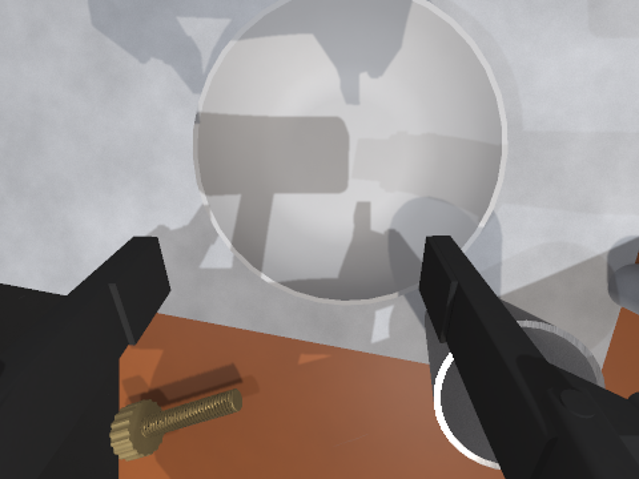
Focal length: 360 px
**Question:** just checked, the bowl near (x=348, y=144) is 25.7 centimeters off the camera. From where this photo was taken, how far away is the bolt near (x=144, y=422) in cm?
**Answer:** It's 29.1 centimeters away.

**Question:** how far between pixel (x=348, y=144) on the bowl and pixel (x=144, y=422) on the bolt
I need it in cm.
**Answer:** It comes to 27.2 centimeters.

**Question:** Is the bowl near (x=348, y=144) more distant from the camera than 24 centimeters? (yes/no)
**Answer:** yes

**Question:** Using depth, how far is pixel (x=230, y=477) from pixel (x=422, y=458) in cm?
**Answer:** It comes to 16.9 centimeters.

